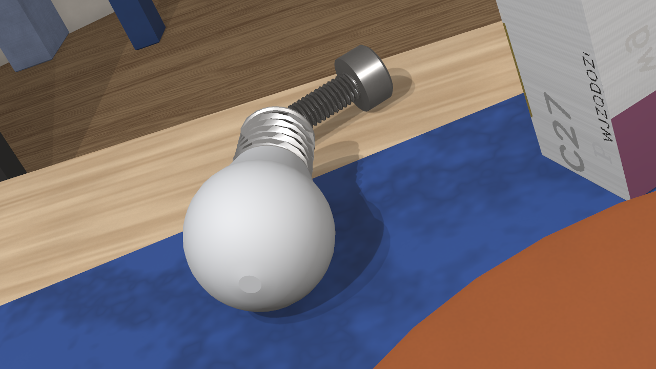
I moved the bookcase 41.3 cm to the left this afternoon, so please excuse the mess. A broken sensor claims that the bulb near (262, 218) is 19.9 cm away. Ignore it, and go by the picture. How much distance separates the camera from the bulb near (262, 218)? approximately 24.9 cm
